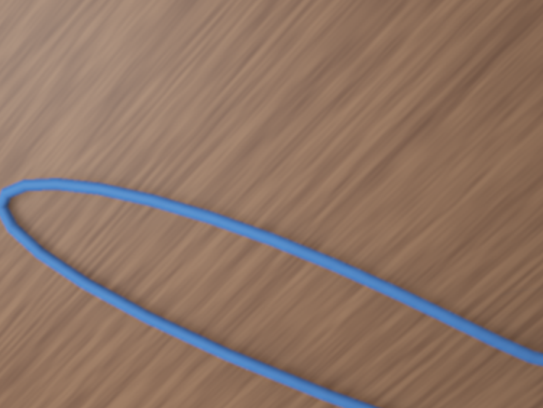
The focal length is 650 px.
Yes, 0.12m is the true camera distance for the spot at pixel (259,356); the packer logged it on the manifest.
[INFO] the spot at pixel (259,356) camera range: 0.12m
